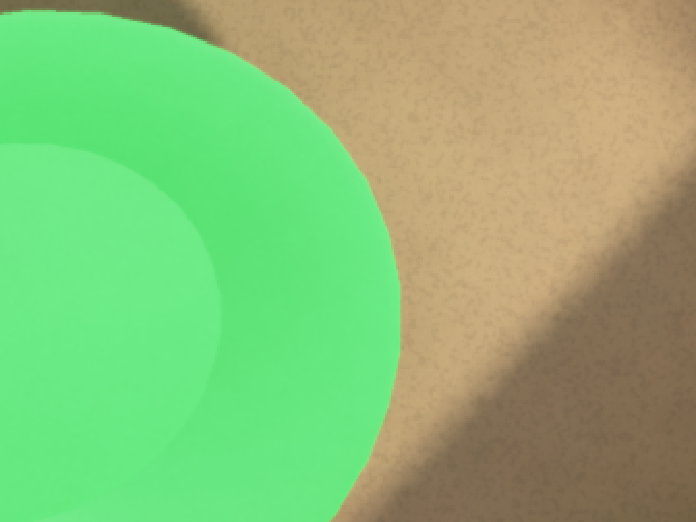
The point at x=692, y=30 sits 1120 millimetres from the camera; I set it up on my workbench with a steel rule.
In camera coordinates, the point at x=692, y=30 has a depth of 1120 millimetres.
